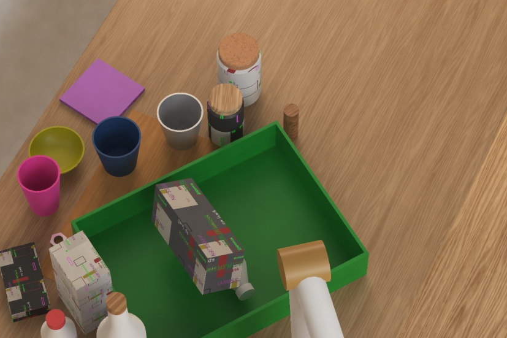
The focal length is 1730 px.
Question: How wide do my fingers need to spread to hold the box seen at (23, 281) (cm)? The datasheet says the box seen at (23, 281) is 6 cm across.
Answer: 6 cm

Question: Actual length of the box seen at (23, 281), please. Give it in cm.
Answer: 12 cm

